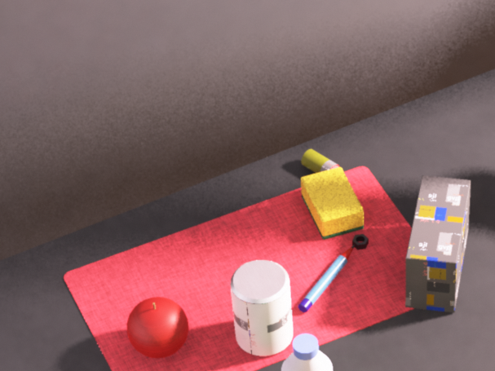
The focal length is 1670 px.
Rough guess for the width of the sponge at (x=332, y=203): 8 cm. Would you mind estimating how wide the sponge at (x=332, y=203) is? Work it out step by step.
Depth: about 228.5 cm
Endpoints: (310, 214), (353, 192)
Span in pixels = sqrt((353 - 310)^2 + (214 - 192)^2) = 48 px
Real span = depth * span in pixels / focal length = 228.5 * 48 / 1670 = 6.6 cm
